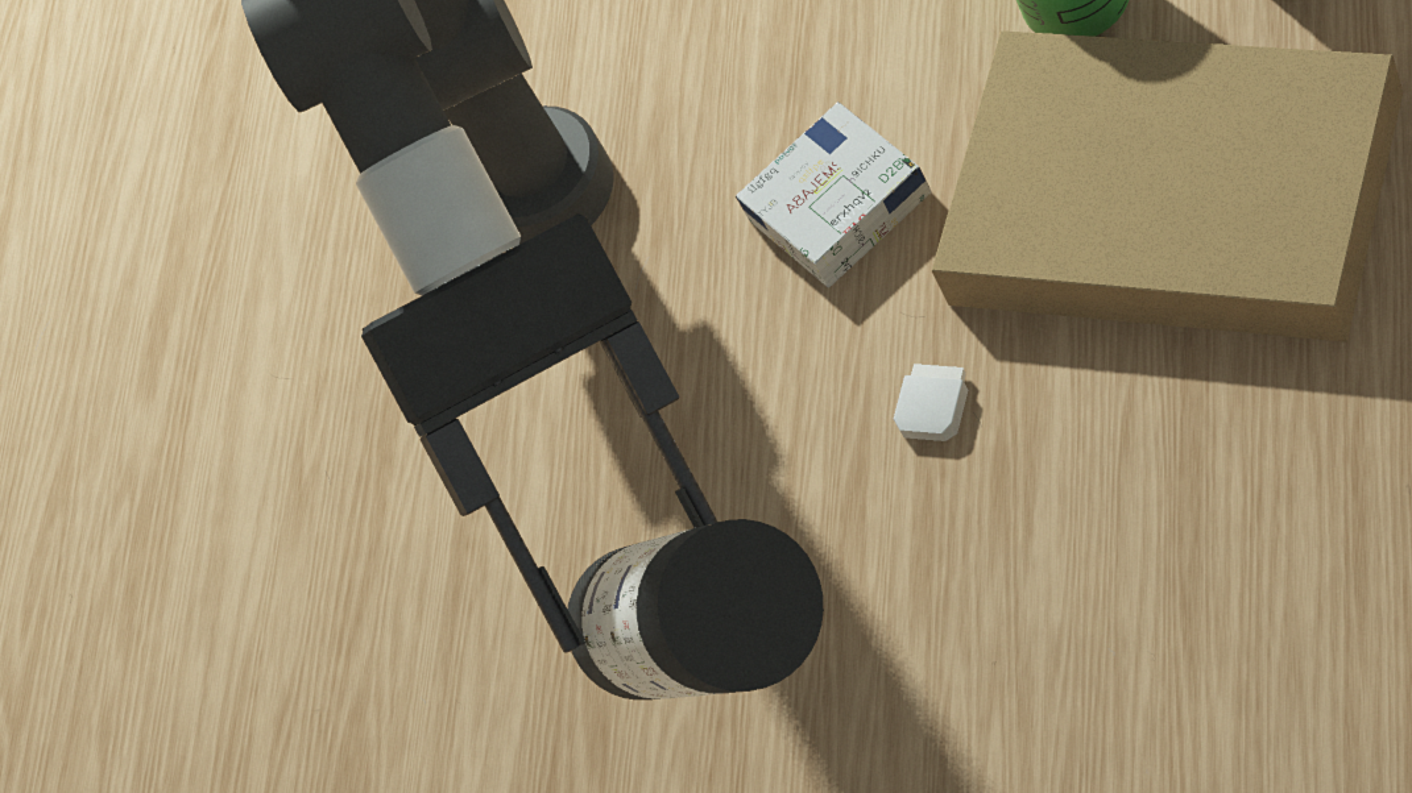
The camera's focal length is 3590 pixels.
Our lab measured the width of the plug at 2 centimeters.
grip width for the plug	2 centimeters
